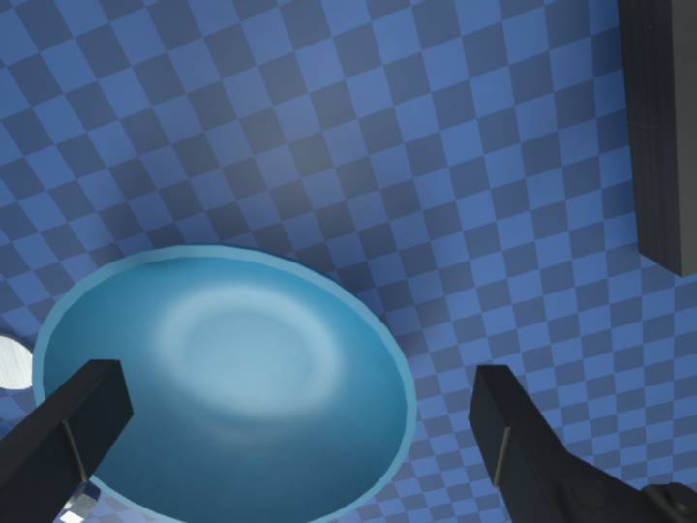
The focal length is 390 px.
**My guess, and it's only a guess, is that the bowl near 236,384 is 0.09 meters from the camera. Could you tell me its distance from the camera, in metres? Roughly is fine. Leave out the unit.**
0.15

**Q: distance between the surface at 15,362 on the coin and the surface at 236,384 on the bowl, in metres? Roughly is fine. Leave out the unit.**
0.08

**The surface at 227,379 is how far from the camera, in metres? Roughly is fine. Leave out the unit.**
0.14

